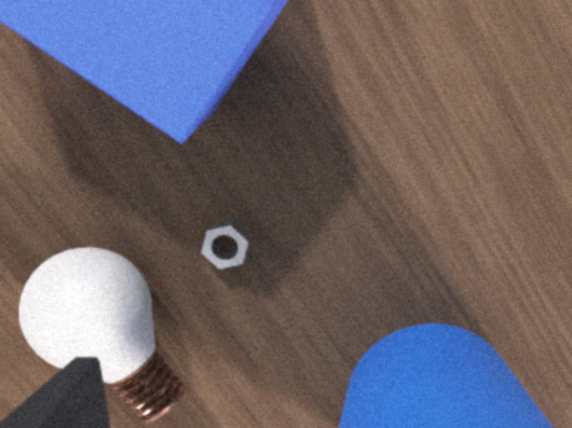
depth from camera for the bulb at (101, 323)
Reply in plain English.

The bulb at (101, 323) sits about 0.194 metres away.

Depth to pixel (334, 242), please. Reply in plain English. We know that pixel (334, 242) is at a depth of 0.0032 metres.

0.0032 metres can't be right. It looks like about 0.217 metres.

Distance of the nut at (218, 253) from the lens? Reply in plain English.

The depth is 0.217 metres.

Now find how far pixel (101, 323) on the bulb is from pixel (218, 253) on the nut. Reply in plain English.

Close to 0.041 metres.

